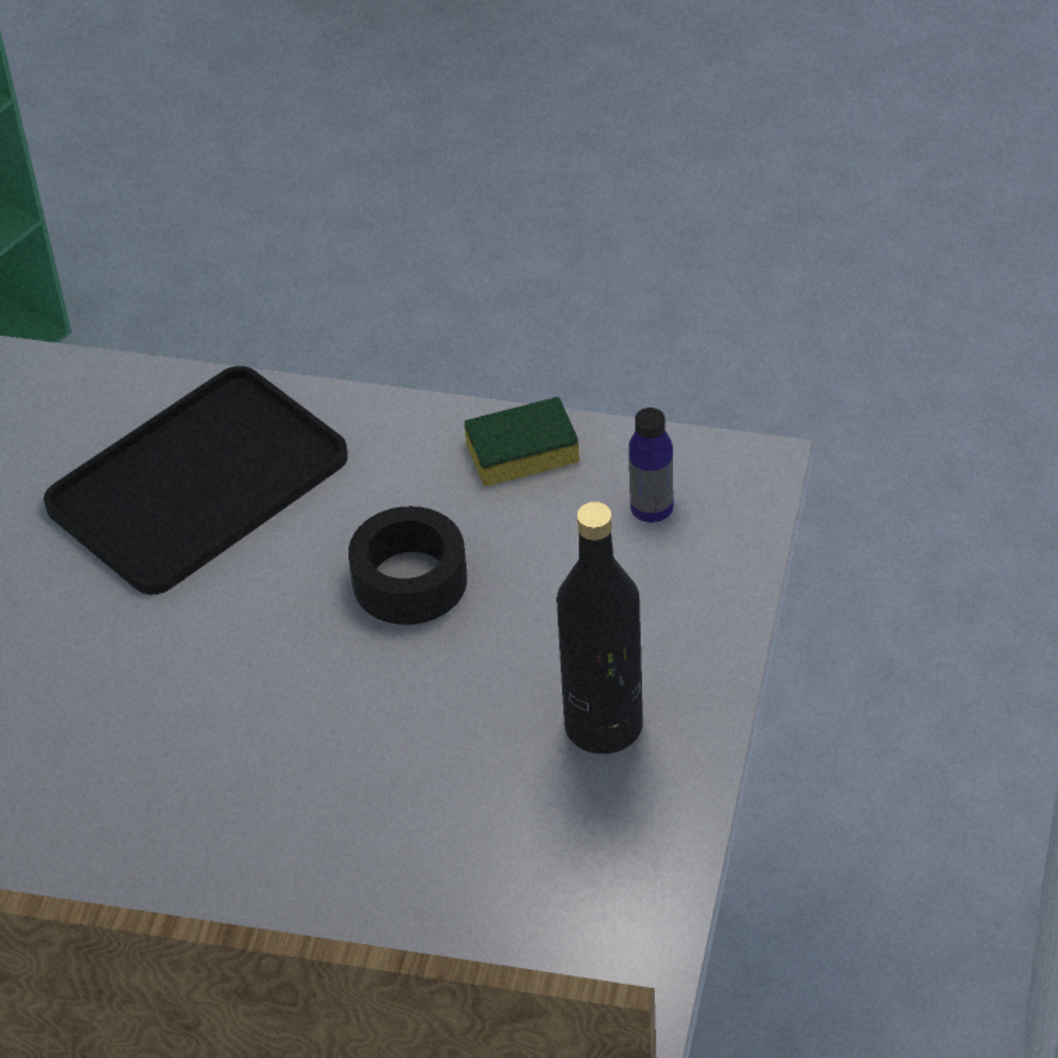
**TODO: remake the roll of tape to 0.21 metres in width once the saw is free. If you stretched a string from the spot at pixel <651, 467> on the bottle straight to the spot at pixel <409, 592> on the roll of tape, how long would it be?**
0.27 metres

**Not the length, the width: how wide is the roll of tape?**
0.11 metres

